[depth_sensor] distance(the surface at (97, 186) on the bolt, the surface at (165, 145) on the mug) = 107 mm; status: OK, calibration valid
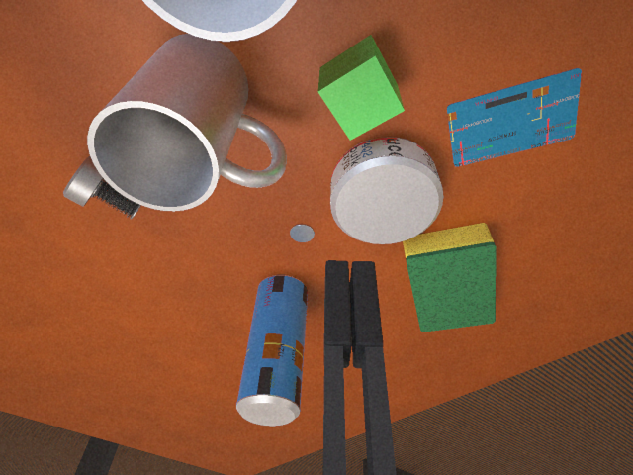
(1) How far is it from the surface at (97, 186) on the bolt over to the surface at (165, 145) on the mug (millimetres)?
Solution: 107 mm
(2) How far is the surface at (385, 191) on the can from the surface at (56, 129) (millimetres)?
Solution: approximately 310 mm
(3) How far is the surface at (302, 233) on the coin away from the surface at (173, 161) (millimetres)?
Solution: approximately 175 mm
